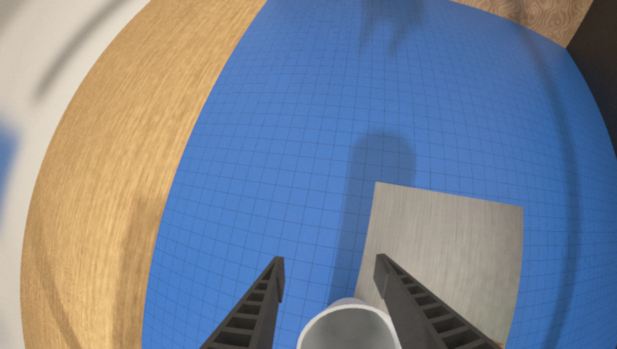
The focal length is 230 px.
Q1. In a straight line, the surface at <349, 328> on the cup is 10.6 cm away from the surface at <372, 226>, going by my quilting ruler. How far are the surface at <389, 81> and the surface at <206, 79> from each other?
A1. Straight line: 109.4 cm.

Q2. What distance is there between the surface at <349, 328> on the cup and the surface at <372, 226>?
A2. 10.6 cm

